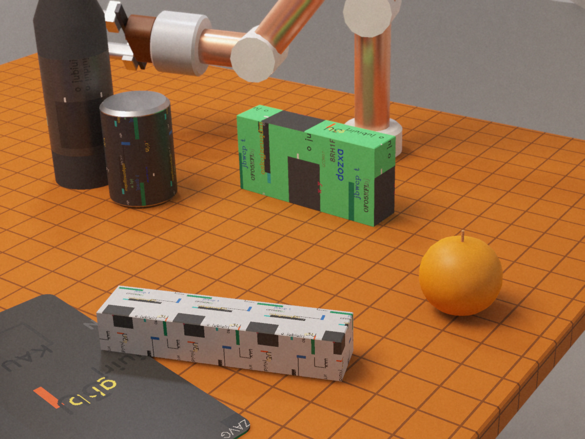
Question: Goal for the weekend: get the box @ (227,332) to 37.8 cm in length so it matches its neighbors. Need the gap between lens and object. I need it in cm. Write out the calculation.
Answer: Real size ≈ 20.9 cm
Edges: (97, 318), (353, 347)
Size in the image = √((353 - 97)² + (347 - 318)²) = 258 px
Focal length ≈ 1020 px
Distance from the camera = focal length · real size / size in the image = 1020 · 20.9 / 258 = 82.6 cm
